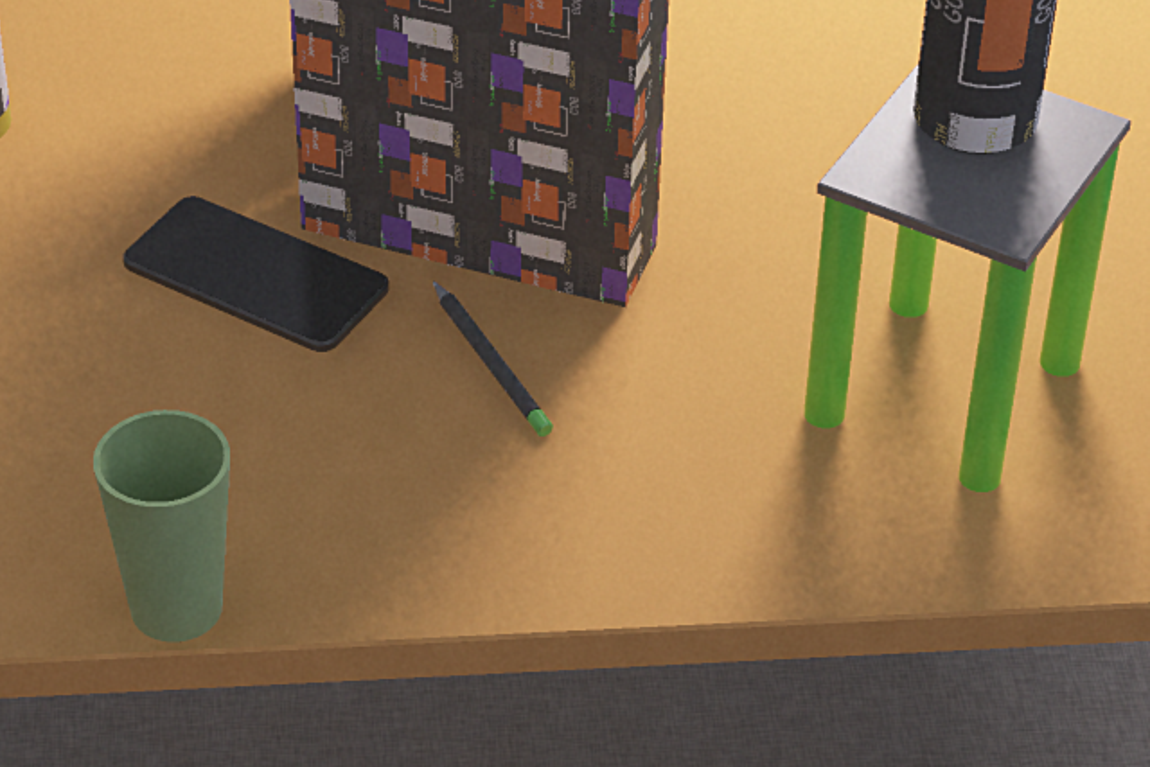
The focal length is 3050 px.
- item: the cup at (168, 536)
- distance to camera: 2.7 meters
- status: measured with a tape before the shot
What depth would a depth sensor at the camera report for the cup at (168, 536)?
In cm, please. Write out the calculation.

Distance from the camera ≈ 270.0 cm (from the question)
Answer: 270.0 cm
